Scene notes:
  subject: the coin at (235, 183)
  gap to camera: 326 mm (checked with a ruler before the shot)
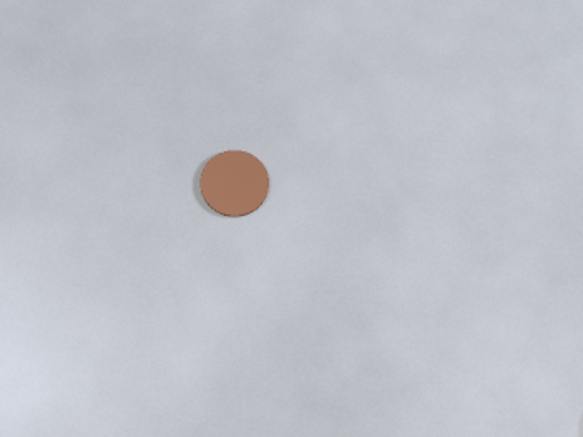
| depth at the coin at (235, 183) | 326 mm |
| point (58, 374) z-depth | 302 mm |
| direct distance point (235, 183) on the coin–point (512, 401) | 153 mm |
